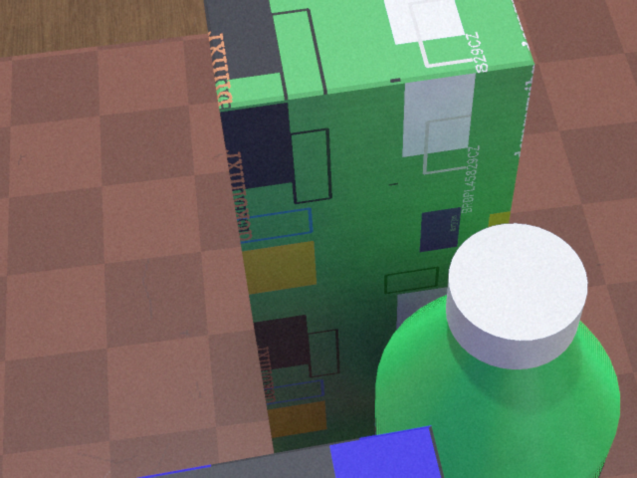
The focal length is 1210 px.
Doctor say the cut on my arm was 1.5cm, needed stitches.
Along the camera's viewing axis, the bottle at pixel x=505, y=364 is 26.6cm out.
